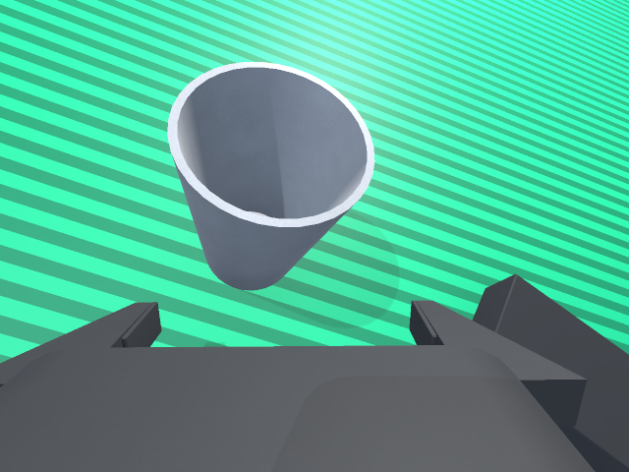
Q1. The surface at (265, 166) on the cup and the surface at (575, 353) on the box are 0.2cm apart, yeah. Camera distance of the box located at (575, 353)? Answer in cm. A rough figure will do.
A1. ~21cm

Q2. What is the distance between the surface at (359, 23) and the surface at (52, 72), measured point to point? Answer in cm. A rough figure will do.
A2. ~26cm

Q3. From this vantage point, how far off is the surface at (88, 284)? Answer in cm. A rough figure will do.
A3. ~18cm

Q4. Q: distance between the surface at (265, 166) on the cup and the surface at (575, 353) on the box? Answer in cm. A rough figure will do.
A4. Roughly 20cm. The 0.2cm figure must have the wrong number or unit.

